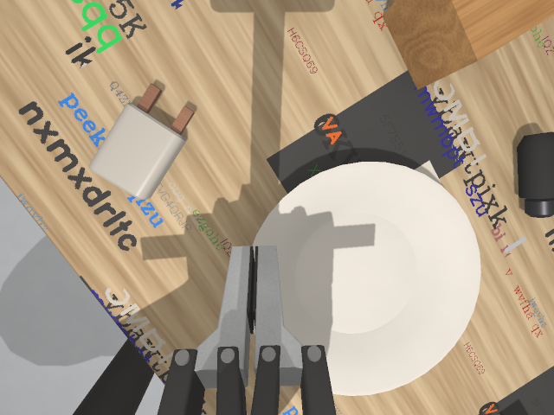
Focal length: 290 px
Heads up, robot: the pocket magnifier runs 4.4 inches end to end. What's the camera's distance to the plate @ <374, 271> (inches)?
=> 8
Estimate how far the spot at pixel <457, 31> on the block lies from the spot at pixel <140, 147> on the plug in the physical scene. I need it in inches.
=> 6.9
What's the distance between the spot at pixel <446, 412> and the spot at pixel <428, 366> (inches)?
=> 2.7
